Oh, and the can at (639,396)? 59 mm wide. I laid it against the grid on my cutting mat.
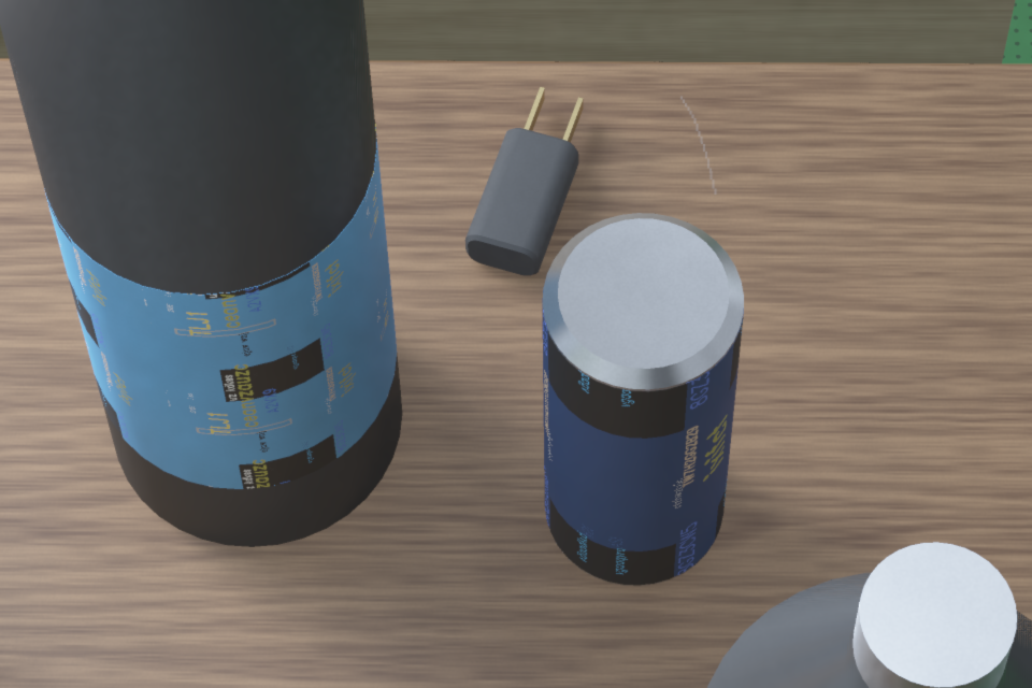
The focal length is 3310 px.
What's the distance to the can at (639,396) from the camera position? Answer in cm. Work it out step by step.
Real span: about 5.9 cm (your figure)
Opposite edges: (543, 399), (734, 399)
Span in the image = 734 - 543 = 191 px
Distance = focal length * real span / span in the image = 3310 * 5.9 / 191 = 102.2 cm
